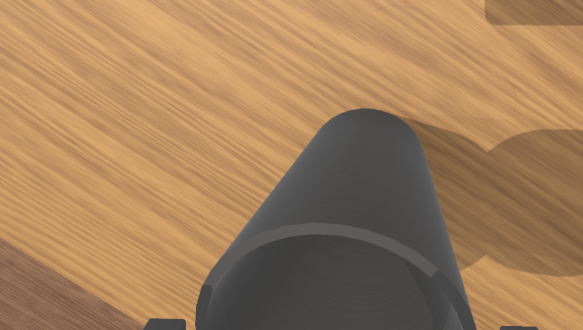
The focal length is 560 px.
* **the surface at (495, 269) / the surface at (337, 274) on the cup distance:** 8.4 centimetres.
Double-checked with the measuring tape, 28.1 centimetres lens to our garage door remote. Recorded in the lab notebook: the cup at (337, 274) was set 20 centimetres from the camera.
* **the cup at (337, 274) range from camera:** 20 centimetres.
